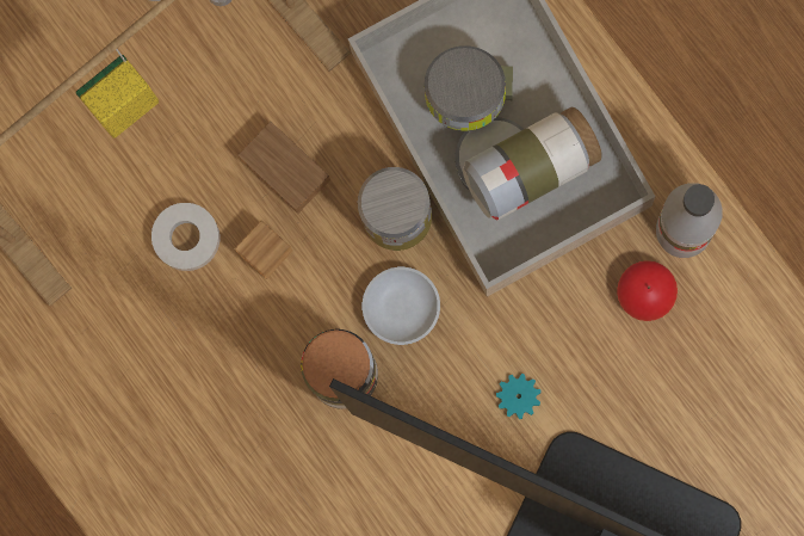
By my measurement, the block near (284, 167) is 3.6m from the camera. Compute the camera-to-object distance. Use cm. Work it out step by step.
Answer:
Depth = 360.0 cm, as given
No estimate is needed, so the answer is 360.0 cm.
